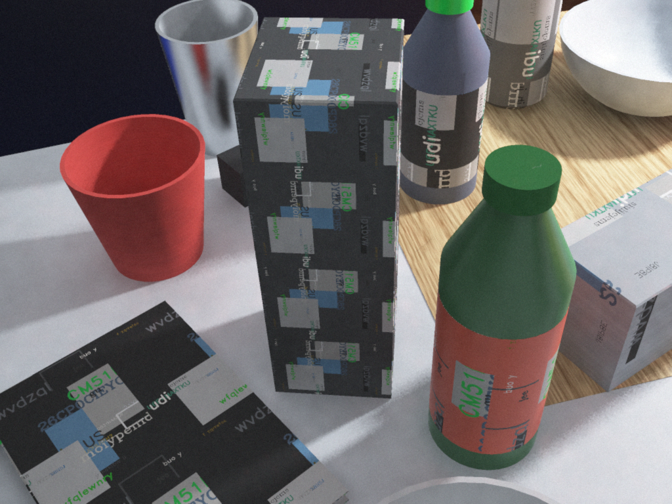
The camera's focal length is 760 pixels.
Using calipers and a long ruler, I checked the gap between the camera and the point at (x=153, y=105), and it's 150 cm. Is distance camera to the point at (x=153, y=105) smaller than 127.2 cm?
No.
